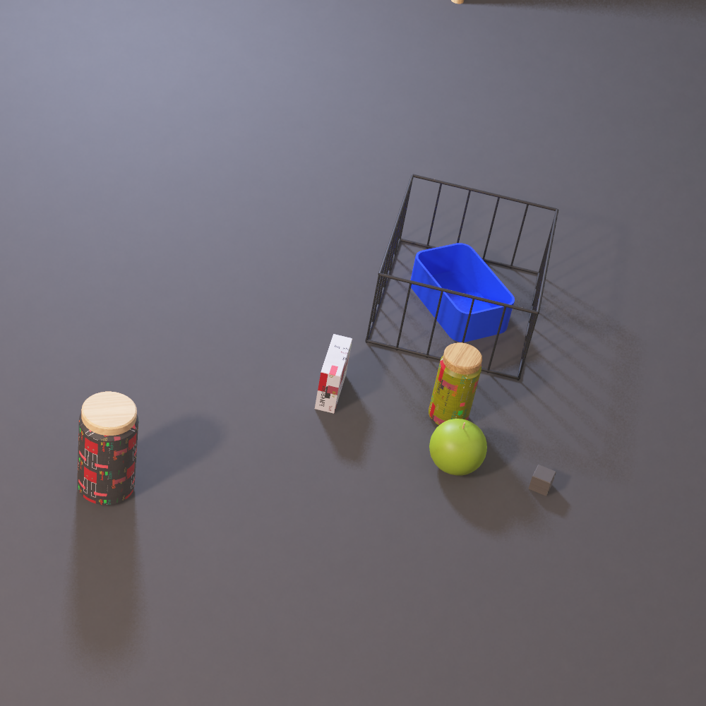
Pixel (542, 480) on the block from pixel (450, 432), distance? 15 centimeters
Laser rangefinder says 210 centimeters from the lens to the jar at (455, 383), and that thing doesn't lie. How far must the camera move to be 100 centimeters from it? 110 centimeters
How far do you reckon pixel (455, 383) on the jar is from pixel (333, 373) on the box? 17 centimeters
